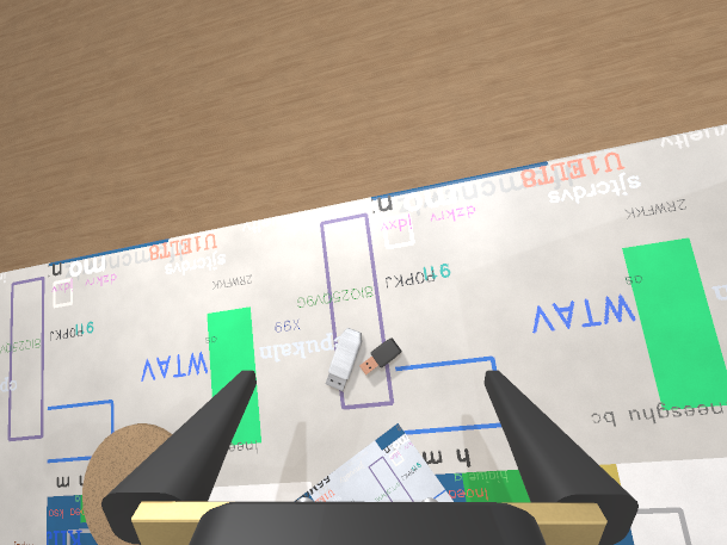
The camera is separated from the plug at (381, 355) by 25.3 cm.
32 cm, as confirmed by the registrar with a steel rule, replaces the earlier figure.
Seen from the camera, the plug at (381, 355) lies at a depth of 32 cm.
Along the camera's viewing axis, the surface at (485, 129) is 151.2 cm out.
